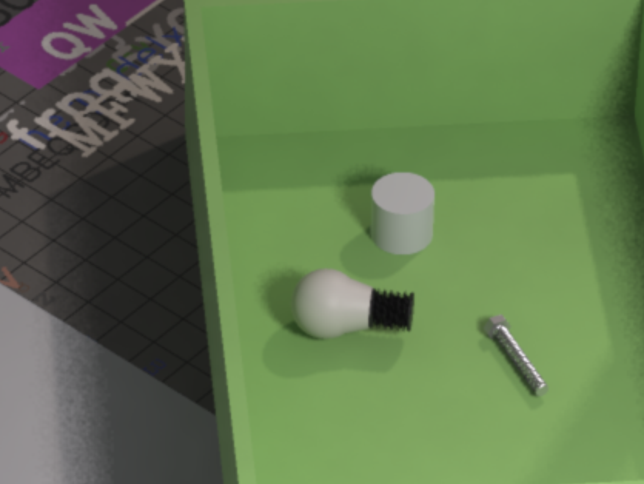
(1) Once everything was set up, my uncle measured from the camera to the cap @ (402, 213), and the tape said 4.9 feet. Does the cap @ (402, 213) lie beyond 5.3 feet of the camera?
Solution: no
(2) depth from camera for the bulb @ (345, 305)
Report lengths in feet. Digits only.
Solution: 4.8
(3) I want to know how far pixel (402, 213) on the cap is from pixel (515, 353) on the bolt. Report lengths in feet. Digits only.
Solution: 0.2
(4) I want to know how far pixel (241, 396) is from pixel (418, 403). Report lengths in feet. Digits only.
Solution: 0.3
